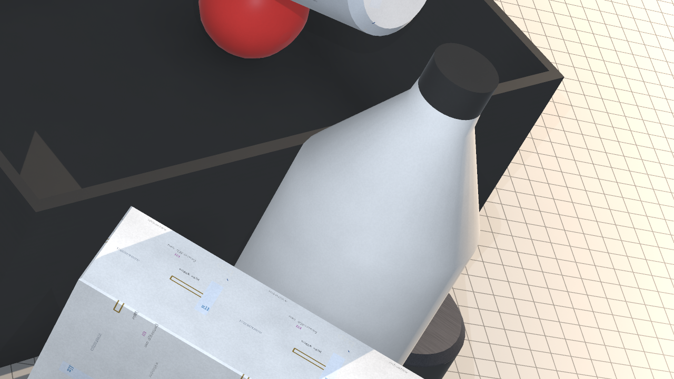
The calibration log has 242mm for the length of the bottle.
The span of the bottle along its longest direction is 242mm.
